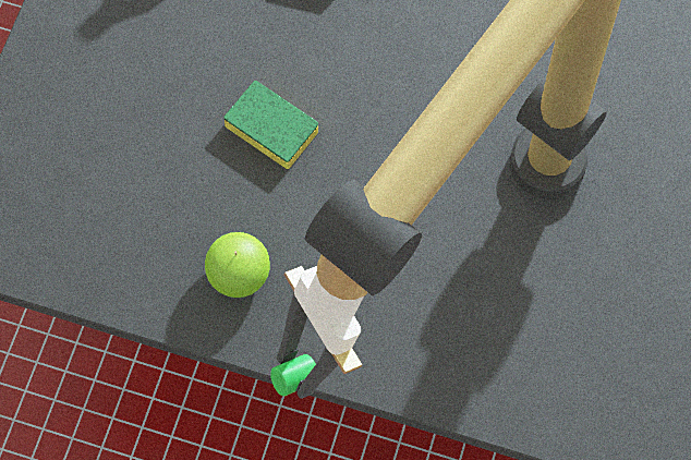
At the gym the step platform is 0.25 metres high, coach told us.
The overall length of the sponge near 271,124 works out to 0.11 metres.
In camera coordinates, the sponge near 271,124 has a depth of 2.4 metres.
